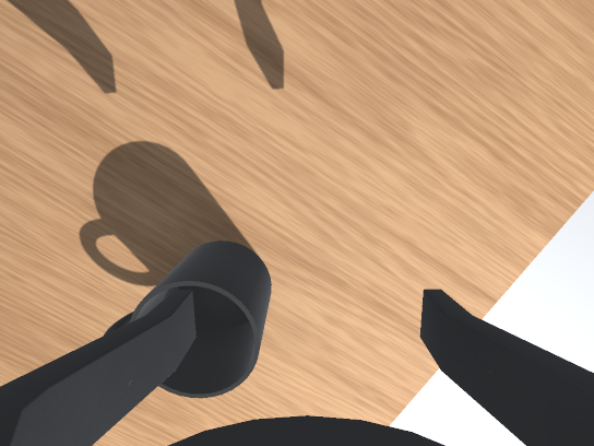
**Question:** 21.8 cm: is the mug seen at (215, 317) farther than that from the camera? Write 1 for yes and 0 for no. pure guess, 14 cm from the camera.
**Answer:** 1

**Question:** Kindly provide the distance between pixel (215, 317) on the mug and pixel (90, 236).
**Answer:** 12.2 cm

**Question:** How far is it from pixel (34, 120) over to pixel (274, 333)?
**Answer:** 25.2 cm

